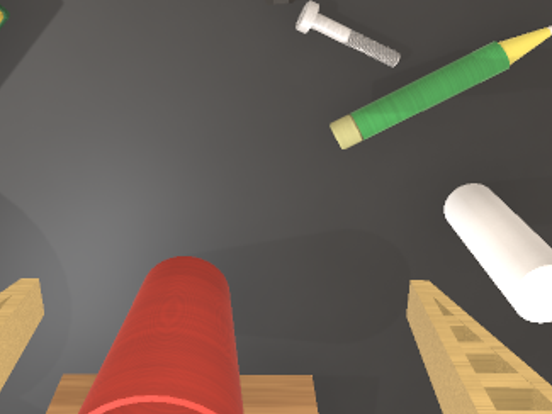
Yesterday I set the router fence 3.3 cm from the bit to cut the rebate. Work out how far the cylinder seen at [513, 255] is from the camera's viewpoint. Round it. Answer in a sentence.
The range from the camera to the cylinder seen at [513, 255] is 23 cm.
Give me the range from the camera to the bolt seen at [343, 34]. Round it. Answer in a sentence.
The bolt seen at [343, 34] is at a depth of 24 cm.
